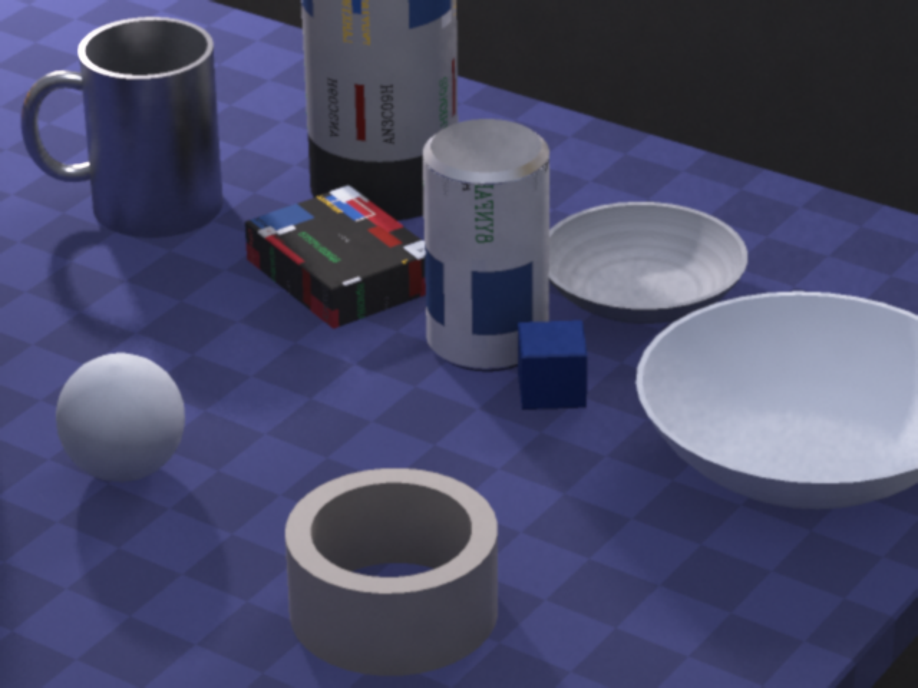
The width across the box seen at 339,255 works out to 0.3ft.
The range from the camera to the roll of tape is 4.6ft.
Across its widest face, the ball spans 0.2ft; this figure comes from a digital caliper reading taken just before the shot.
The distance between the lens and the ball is 4.8ft.
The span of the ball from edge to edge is 0.2ft.
